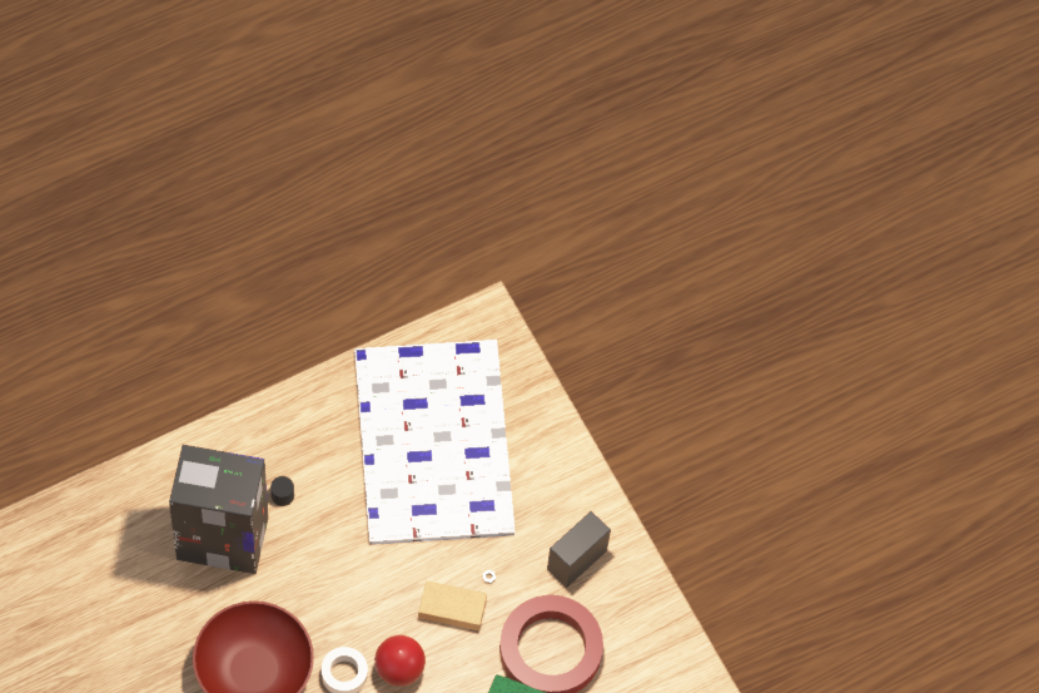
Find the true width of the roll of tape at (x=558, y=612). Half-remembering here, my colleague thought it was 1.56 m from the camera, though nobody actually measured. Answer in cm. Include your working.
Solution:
Distance ~ 384.5 cm
Opposite edges: (505, 620), (598, 668)
Apparent size = sqrt((598 - 505)**2 + (668 - 620)**2) = 105 px
Focal length ~ 3460 px
True size = distance * apparent size / focal length = 384.5 * 105 / 3460 = 11.7 cm
